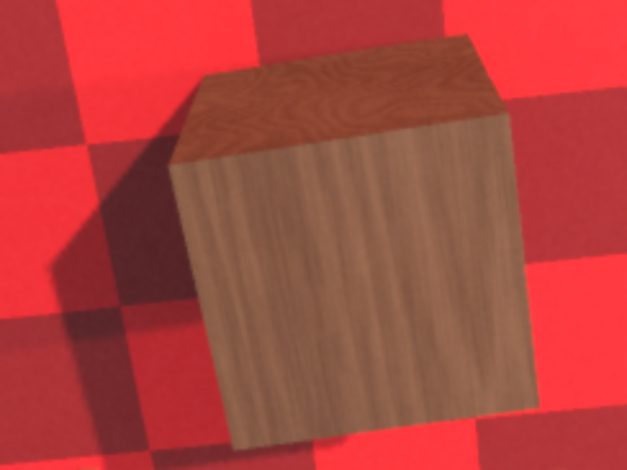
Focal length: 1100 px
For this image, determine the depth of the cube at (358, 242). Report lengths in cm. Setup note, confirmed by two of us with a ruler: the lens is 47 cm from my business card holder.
That's 14.2 cm.
